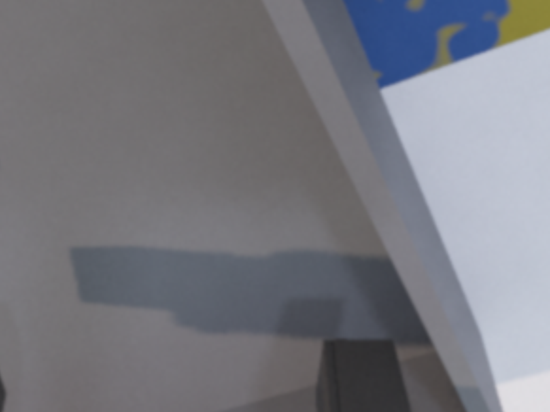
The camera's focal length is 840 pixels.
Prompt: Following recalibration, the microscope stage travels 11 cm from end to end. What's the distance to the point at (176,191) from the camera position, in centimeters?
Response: 12.6 cm.

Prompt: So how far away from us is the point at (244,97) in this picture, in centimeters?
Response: 11.5 cm.

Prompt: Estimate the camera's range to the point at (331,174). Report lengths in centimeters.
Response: 12.6 cm.

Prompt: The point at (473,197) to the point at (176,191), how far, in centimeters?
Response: 4.7 cm.

